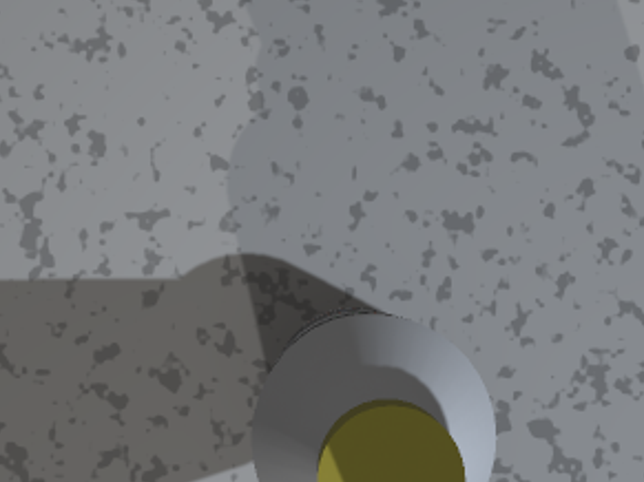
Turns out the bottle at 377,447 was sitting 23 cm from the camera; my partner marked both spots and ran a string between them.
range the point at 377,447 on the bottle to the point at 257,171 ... 24.8 cm.
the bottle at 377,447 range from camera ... 23 cm.
